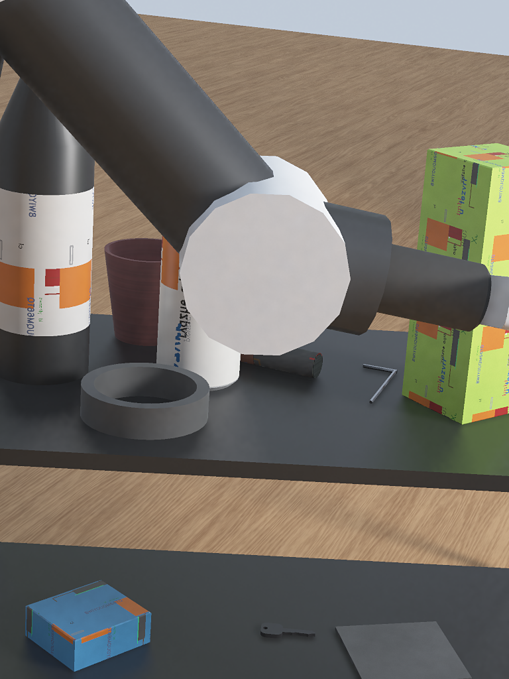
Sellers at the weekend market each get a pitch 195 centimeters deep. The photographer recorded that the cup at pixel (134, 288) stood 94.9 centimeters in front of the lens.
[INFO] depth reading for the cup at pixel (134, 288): 94.9 centimeters
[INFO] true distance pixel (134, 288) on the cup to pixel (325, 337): 14.4 centimeters
